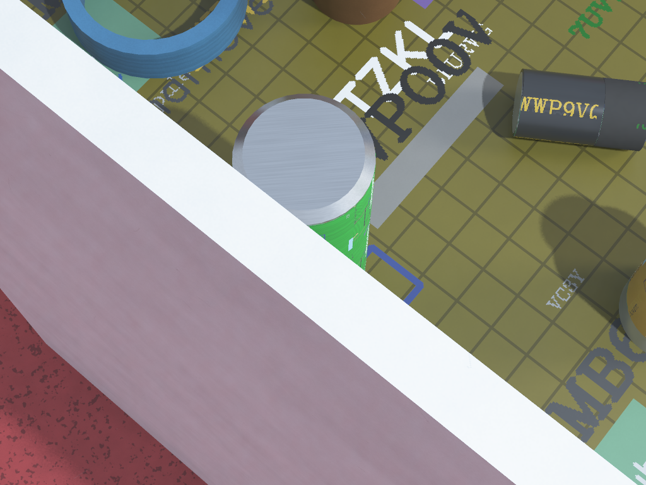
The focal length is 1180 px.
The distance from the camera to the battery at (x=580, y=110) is 550 mm.
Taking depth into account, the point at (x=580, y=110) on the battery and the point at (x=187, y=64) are 193 mm apart.
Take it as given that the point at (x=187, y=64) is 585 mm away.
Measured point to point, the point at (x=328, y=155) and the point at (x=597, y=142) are 184 mm apart.
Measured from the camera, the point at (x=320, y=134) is 432 mm away.
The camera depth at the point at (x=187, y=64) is 585 mm.
